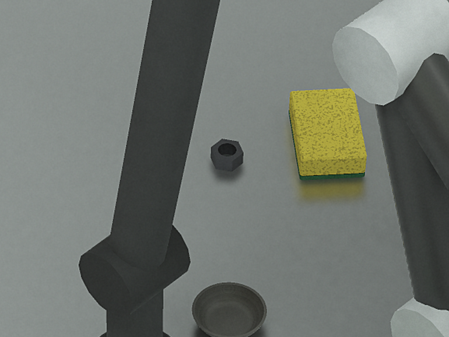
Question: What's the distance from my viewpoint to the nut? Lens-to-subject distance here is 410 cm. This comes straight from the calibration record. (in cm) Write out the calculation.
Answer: Distance = 410.0 cm (from the question)
Answer: 410.0 cm
